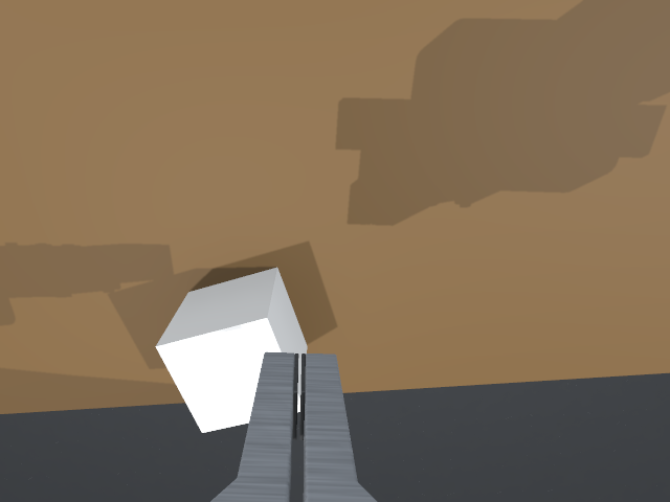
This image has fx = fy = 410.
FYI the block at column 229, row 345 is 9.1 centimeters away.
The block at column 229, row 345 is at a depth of 9.1 centimeters.
